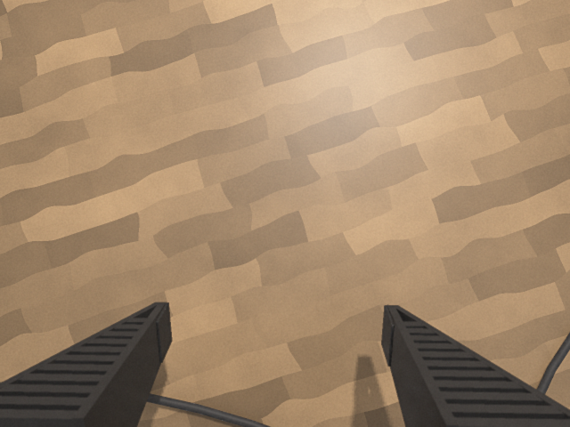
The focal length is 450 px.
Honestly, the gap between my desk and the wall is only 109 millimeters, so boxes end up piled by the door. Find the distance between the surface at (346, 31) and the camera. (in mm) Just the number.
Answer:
222
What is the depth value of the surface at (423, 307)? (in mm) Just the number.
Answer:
203
